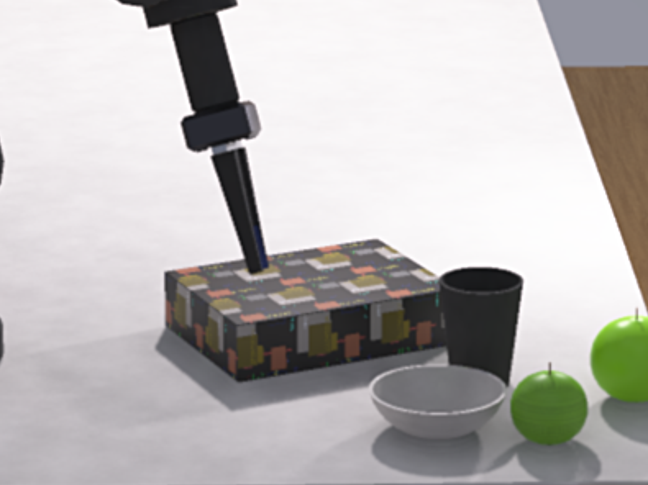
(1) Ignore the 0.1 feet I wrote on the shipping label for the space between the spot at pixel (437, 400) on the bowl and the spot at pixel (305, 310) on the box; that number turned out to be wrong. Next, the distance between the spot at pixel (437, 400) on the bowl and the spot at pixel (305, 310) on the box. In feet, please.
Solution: Around 0.5 feet
